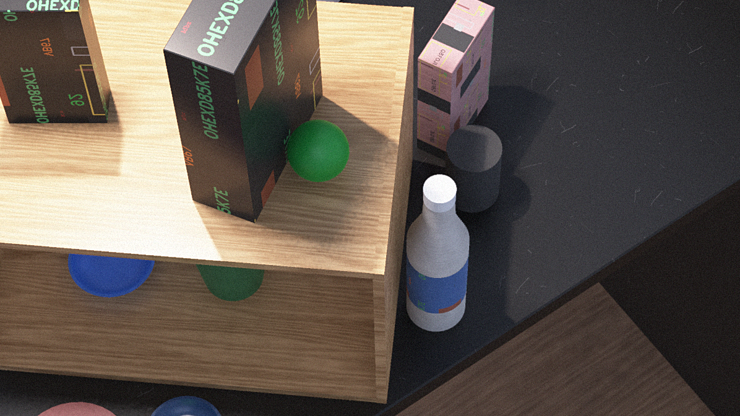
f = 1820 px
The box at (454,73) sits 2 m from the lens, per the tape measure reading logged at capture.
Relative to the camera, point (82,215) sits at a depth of 1.8 m.
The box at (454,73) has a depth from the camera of 2 m.
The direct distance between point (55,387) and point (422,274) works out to 0.4 m.
